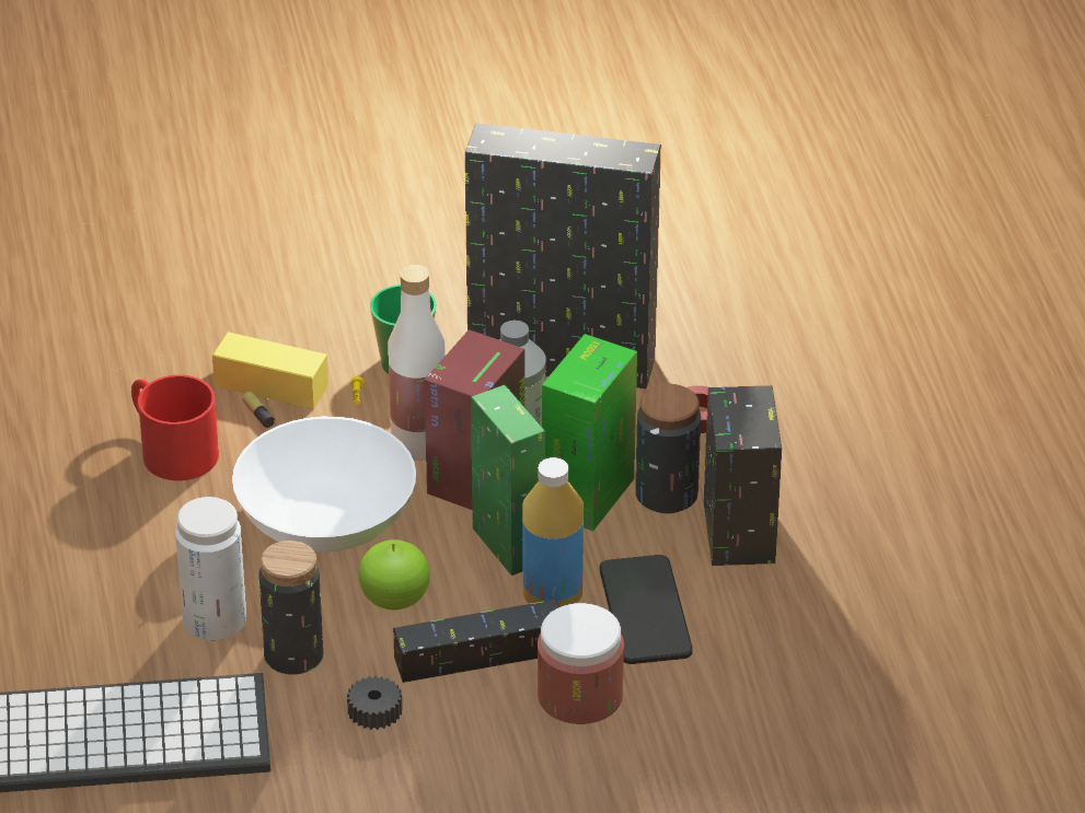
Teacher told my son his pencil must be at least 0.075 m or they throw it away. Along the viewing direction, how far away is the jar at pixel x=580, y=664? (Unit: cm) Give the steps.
True size ≈ 11.9 cm
Endpoints: (580, 603), (580, 723)
Size in the image = 723 - 603 = 120 px
Focal length ≈ 3820 px
Distance from the camera = focal length · true size / size in the image = 3820 · 11.9 / 120 = 378.8 cm
